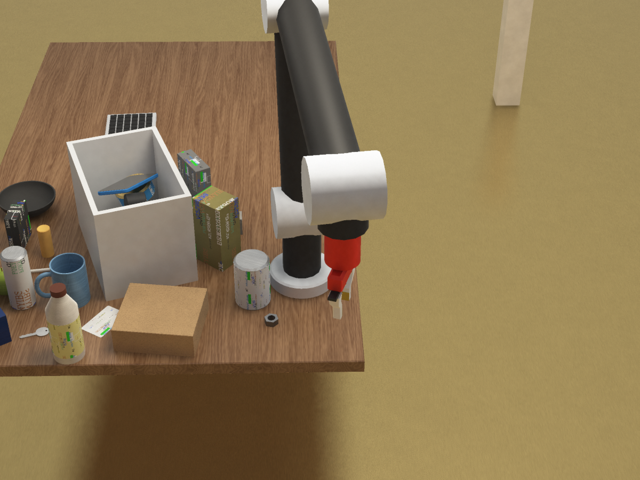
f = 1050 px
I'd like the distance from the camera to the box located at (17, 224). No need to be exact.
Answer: 2.3 meters
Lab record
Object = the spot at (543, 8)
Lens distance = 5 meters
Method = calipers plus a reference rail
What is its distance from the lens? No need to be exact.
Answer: 5 meters
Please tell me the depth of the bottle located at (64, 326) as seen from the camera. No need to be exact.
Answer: 2 meters
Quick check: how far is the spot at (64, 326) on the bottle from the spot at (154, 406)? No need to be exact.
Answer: 0.9 meters
